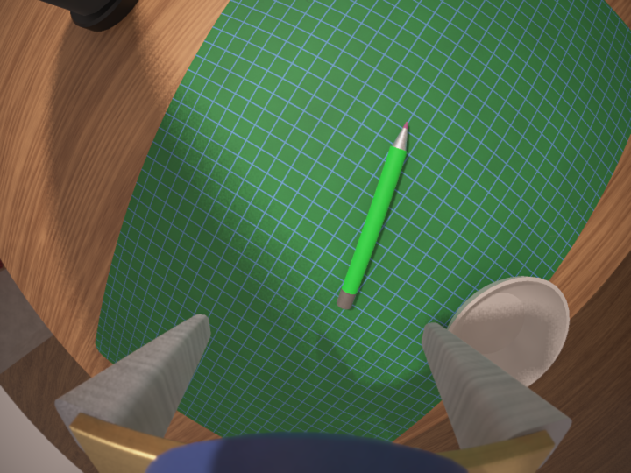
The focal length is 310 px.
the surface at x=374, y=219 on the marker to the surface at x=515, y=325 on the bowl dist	16 cm
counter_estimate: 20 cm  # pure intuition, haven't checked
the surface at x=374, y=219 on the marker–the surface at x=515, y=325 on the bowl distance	16 cm
